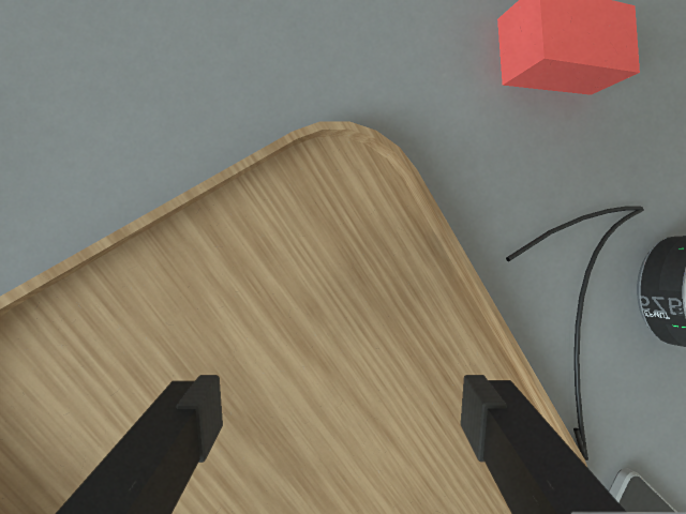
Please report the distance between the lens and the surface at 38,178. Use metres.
0.146 m
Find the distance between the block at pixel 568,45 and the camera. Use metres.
0.205 m
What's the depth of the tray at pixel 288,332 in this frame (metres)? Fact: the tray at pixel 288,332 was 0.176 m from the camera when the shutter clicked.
0.176 m
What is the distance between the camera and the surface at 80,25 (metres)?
0.152 m
